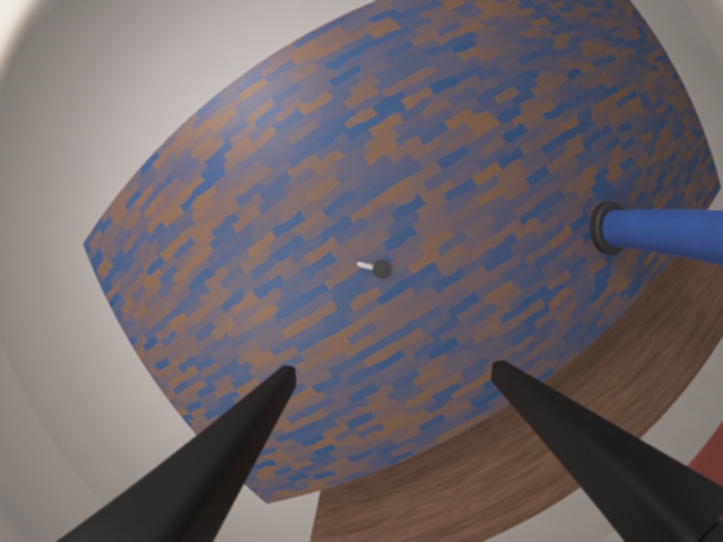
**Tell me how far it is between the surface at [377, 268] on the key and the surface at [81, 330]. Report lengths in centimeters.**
around 223.6 centimeters

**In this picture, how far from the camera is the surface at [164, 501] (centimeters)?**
around 3.2 centimeters

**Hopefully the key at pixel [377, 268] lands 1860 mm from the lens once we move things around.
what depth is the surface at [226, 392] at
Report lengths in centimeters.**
around 45.1 centimeters

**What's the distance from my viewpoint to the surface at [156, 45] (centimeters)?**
around 106.2 centimeters

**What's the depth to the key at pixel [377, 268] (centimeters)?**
around 40.4 centimeters

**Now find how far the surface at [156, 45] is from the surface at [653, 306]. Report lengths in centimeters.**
around 252.4 centimeters

